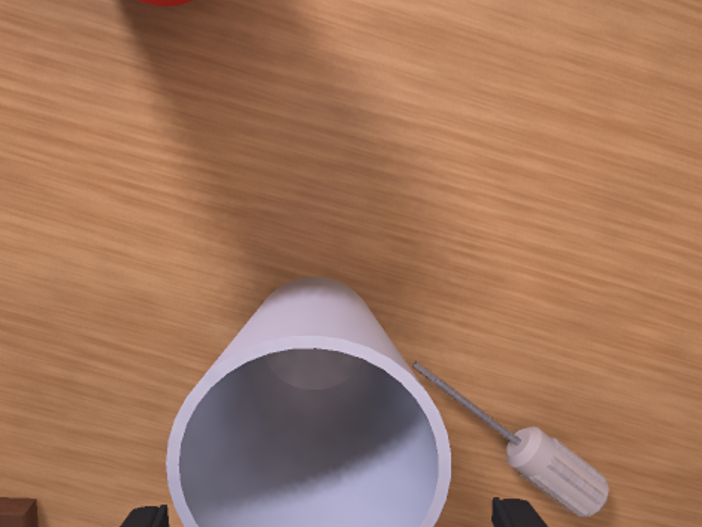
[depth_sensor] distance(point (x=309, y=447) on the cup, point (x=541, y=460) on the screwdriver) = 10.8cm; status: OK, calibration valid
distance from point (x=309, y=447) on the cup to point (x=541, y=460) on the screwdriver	10.8cm.
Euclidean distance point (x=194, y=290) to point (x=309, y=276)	5.2cm.
